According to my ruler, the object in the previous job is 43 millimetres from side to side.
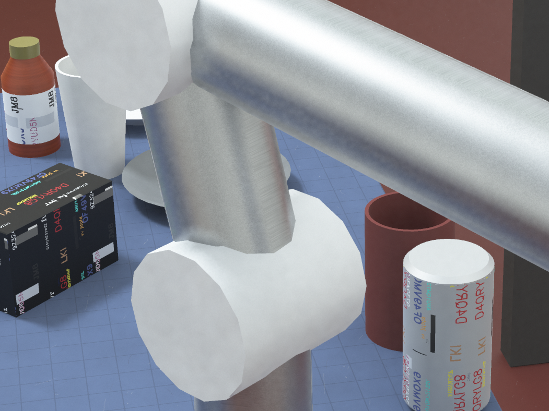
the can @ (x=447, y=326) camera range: 1200 millimetres
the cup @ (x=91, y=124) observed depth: 1599 millimetres
